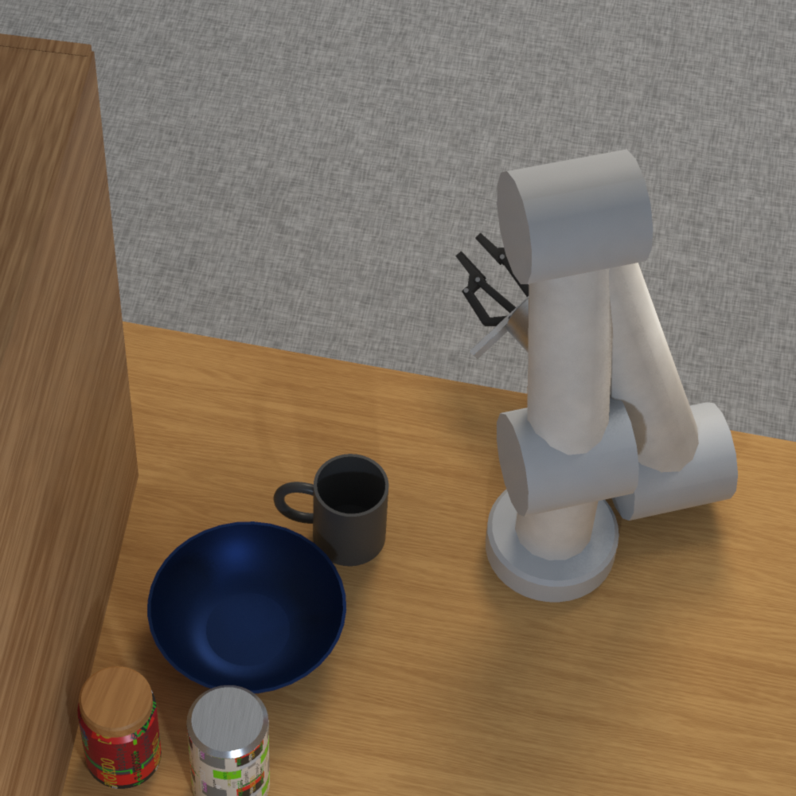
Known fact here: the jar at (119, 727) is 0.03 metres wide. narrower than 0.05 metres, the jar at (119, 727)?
yes

